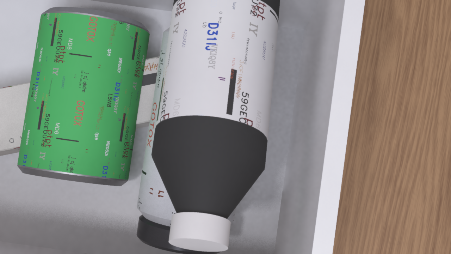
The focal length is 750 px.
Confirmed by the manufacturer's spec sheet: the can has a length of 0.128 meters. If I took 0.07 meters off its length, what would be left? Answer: Going by the figure you gave, it's 0.058 meters.
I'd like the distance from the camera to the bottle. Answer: The depth is 0.431 meters.
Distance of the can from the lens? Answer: It's 0.555 meters away.
